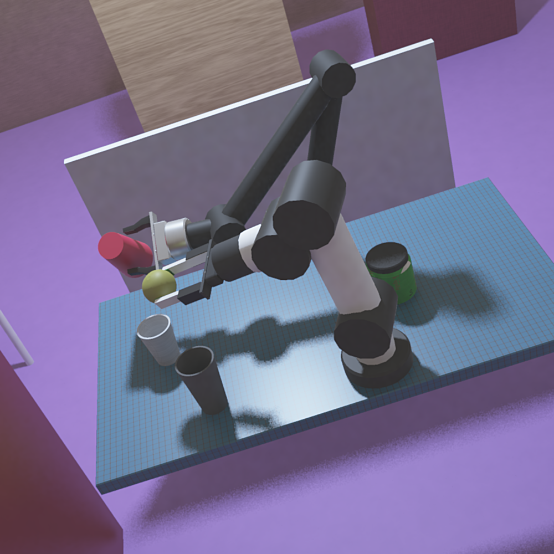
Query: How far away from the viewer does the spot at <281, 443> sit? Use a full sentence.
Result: The spot at <281, 443> has a depth from the camera of 7.7 ft.
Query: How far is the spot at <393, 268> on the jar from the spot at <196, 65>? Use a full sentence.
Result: In the real scene, the spot at <393, 268> on the jar and the spot at <196, 65> are separated by 6.4 ft, point to point.
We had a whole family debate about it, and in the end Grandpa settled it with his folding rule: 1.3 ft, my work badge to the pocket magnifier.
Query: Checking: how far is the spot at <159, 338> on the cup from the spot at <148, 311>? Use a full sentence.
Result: A straight line from the spot at <159, 338> on the cup to the spot at <148, 311> would be 0.7 ft long.
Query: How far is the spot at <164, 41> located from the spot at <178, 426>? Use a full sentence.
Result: Measured in 3D, the distance from the spot at <164, 41> to the spot at <178, 426> is 6.7 ft.
